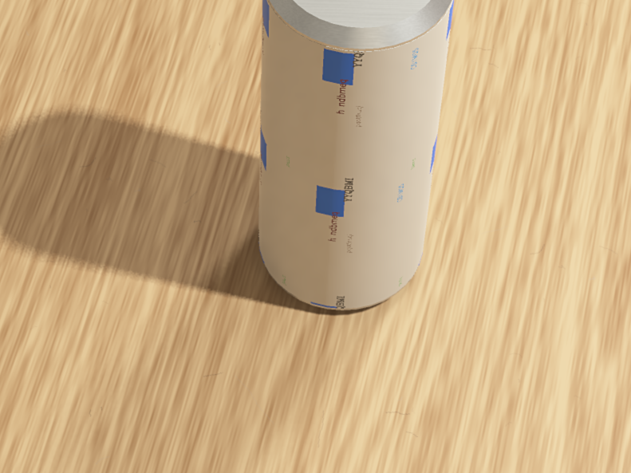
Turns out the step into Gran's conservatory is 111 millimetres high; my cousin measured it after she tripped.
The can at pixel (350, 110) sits 586 millimetres from the camera.
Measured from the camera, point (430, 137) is 617 millimetres away.
